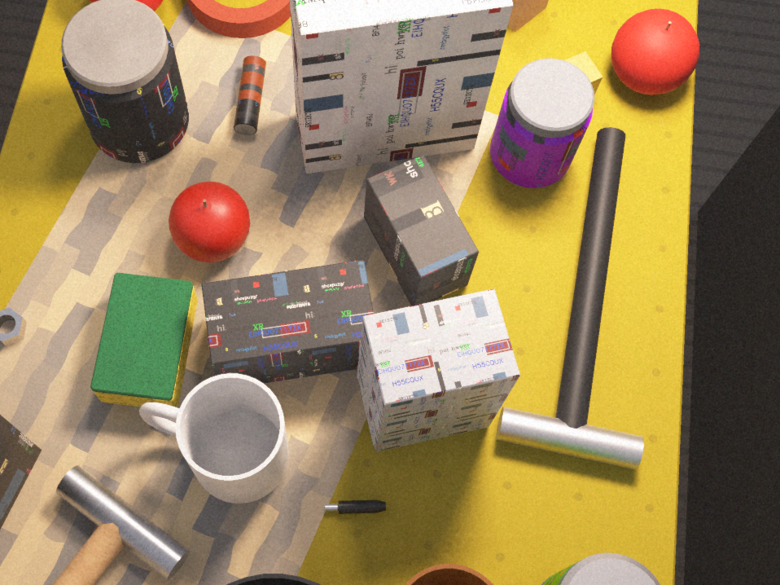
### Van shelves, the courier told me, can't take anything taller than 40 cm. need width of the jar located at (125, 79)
Close to 8.5 cm.

